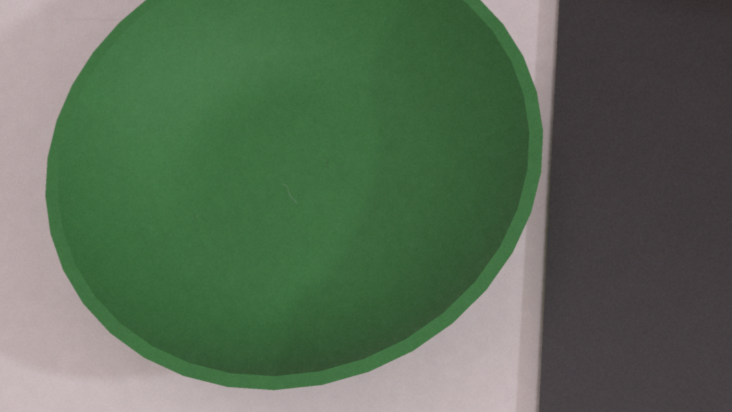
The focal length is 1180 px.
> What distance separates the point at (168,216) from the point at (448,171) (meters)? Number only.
0.069
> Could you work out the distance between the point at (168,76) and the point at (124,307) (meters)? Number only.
0.065
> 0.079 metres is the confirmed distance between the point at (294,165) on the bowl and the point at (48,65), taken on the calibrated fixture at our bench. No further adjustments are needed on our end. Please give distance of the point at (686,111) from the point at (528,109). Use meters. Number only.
0.044
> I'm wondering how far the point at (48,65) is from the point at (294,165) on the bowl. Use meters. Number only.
0.079
